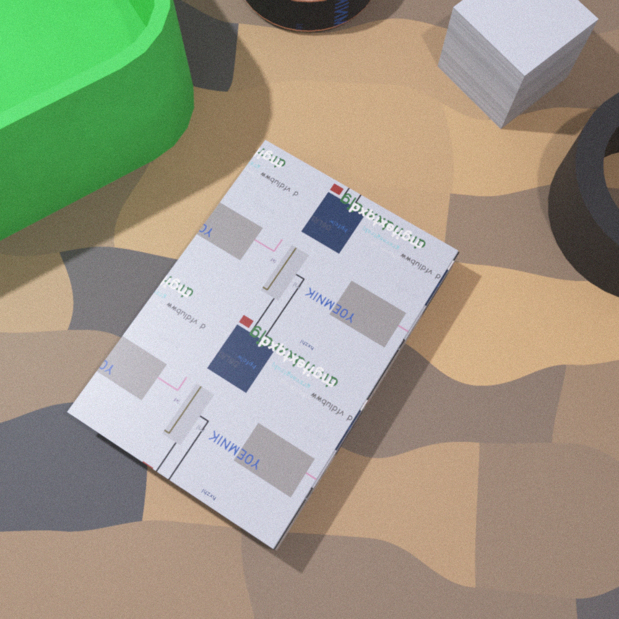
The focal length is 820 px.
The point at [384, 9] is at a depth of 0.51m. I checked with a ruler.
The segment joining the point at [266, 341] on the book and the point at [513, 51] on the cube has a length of 0.202m.
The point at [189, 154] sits 0.48m from the camera.
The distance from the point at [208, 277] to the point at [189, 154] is 0.09m.
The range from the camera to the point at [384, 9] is 0.51m.
